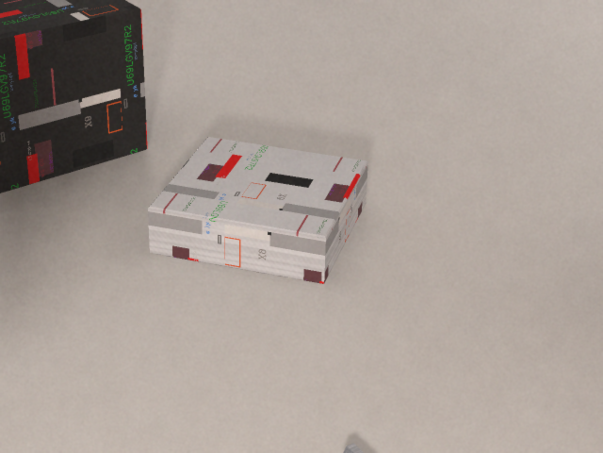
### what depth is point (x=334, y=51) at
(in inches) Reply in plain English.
Around 30.7 in.

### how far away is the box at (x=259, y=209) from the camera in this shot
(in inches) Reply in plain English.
About 21.6 in.

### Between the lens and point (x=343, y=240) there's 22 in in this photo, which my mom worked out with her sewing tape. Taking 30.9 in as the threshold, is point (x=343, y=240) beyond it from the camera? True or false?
False

